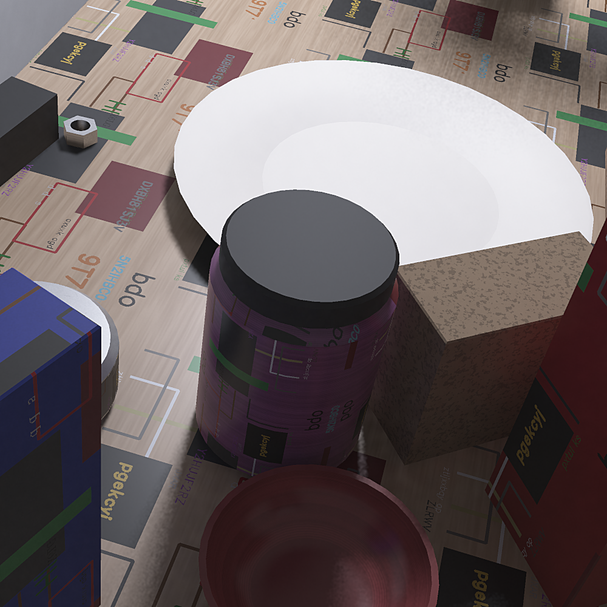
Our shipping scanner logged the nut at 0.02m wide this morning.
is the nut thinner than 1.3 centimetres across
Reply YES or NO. NO
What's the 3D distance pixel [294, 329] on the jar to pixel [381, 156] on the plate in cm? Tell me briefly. Straight line: 29.1 centimetres.
